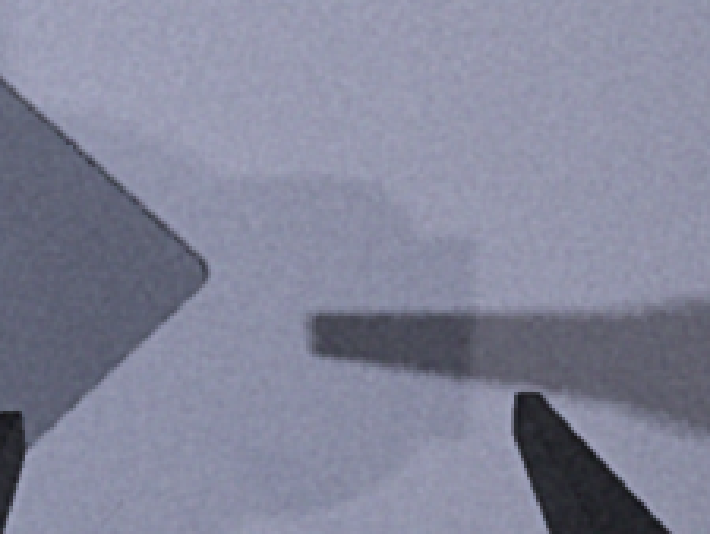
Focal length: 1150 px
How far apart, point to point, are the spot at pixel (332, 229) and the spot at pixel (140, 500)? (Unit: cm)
5.8

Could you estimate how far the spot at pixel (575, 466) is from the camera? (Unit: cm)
12.6

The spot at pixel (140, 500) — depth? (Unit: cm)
18.9

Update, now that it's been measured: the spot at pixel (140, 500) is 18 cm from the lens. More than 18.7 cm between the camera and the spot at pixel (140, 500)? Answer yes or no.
no

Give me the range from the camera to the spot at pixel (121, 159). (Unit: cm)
15.7

